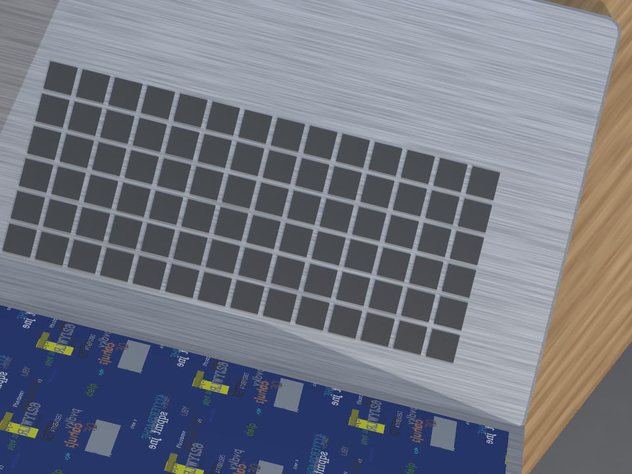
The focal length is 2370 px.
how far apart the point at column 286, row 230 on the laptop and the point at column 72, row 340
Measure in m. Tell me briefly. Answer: Estimated: 0.14 meters.
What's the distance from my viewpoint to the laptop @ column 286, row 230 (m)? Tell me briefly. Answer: Approximately 1.34 meters.
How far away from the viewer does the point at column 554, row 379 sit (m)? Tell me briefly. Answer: Around 1.35 meters.
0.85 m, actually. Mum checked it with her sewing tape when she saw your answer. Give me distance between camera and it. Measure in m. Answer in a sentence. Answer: The depth is 0.85 meters.
